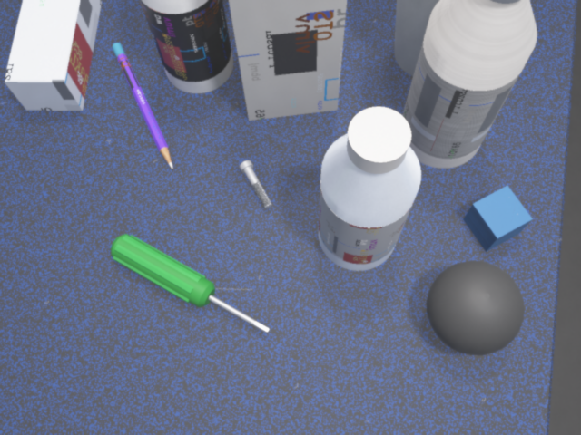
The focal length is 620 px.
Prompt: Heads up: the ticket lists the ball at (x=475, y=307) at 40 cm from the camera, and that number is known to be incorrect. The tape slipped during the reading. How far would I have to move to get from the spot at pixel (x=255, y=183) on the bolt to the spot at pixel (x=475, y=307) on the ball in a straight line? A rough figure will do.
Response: 17 cm.

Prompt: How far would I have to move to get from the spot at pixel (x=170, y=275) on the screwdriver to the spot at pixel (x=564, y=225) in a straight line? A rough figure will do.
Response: 98 cm.

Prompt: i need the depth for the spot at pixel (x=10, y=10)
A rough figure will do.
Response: 50 cm.

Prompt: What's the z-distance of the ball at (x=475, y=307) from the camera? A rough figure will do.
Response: 35 cm.

